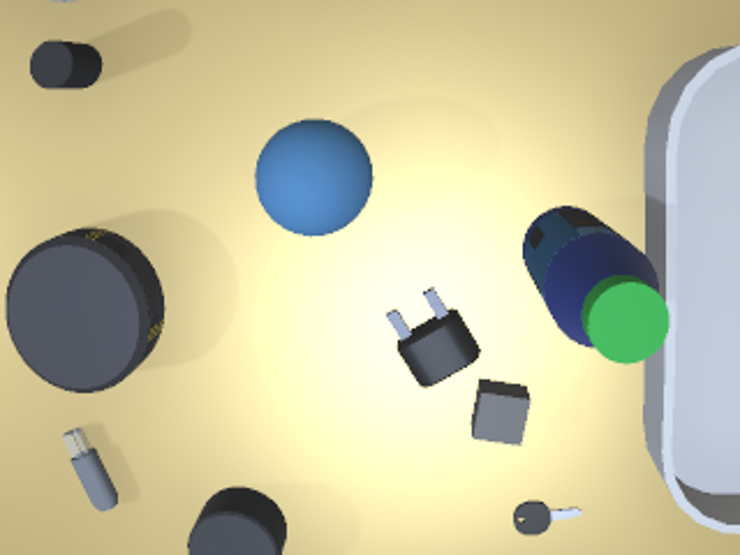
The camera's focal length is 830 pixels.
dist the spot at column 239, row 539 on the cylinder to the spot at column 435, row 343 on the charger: 15.5 centimeters
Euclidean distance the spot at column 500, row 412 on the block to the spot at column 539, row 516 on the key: 8 centimeters
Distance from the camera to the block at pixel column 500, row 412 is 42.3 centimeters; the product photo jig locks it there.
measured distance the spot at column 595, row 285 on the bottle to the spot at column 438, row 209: 14.6 centimeters
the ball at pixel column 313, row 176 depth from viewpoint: 37.1 centimeters
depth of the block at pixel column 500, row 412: 42.3 centimeters
